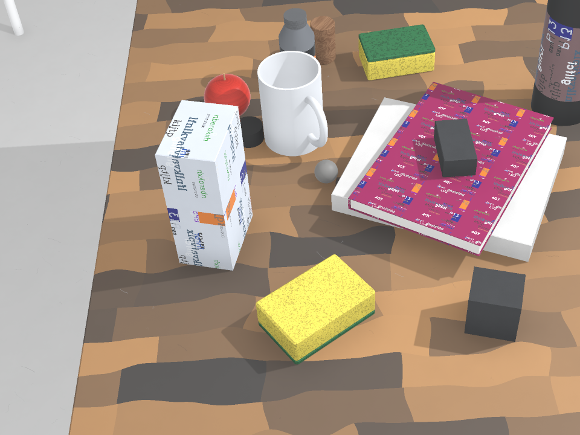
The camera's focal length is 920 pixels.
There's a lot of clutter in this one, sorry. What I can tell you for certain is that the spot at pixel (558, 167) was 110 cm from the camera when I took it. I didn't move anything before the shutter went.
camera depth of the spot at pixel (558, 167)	110 cm
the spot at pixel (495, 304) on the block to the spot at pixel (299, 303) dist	19.6 cm
